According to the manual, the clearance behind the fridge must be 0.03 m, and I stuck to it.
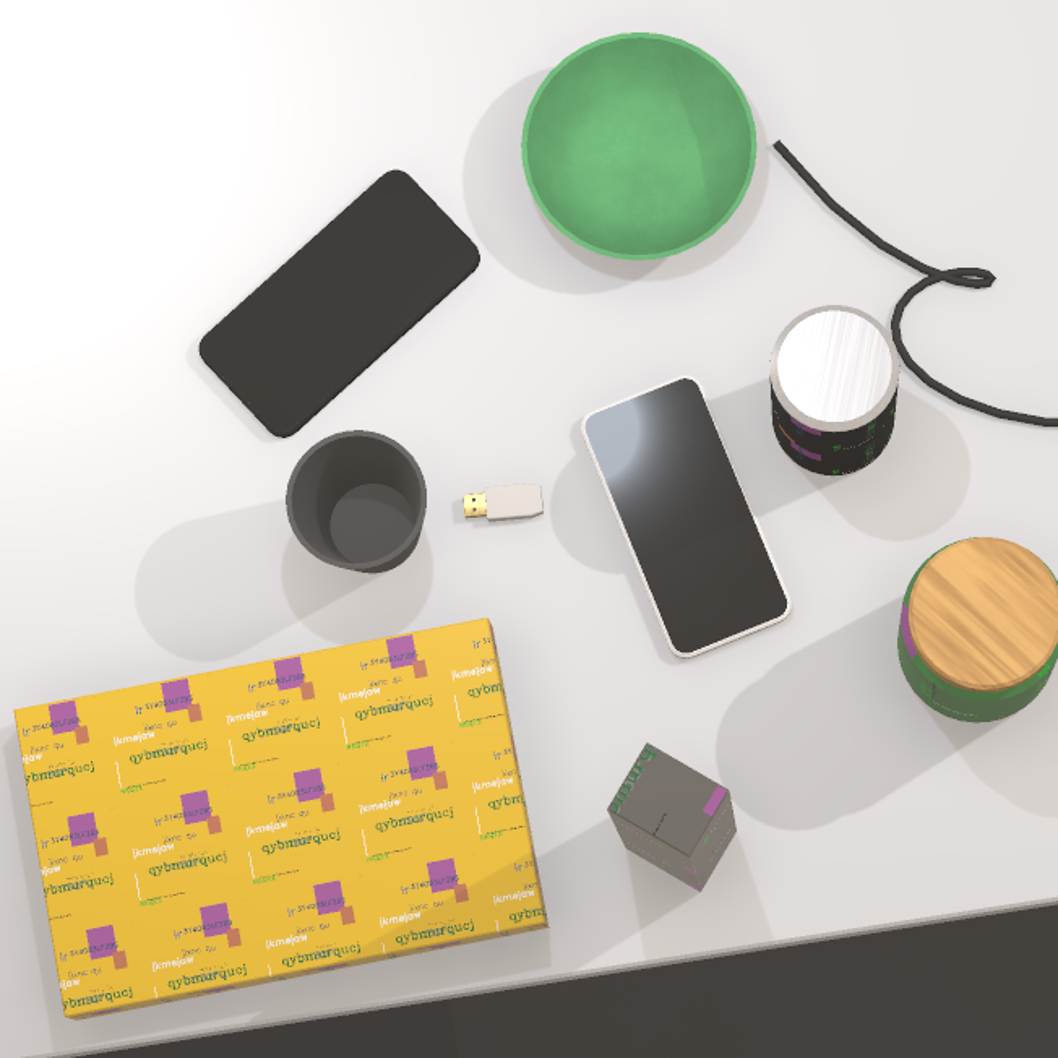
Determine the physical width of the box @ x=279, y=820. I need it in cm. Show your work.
Depth ≈ 197.4 cm
Endpoints: (248, 664), (308, 974)
Span in the image = √((308 − 248)² + (974 − 664)²) = 316 px
Focal length ≈ 3780 px
True span = depth × span in the image / focal length = 197.4 × 316 / 3780 = 16.5 cm
